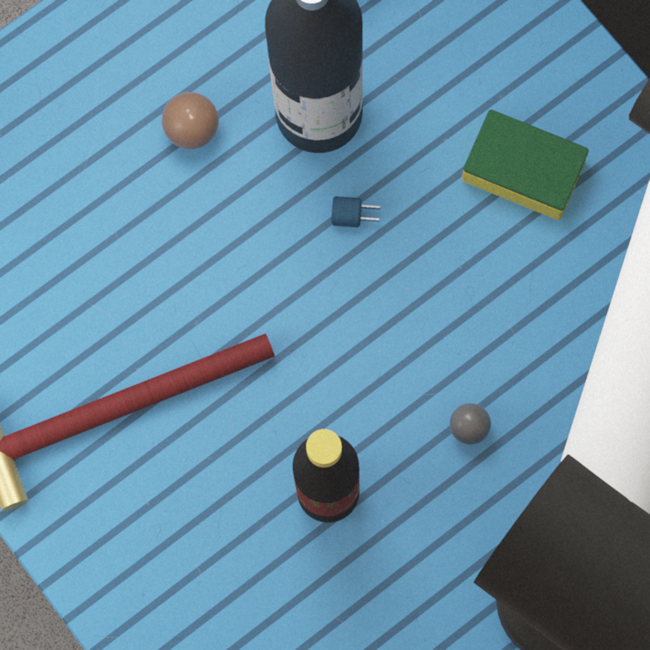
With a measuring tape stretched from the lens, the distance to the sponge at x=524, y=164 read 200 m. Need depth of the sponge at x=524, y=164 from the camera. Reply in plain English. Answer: It looks closer to 202cm, so I'd double-check that 200 m.
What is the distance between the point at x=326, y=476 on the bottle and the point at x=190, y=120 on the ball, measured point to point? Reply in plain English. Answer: 41.6cm
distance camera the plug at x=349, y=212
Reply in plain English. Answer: About 202.5cm.
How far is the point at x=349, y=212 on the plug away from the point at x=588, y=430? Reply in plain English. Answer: Just about 84.7cm.
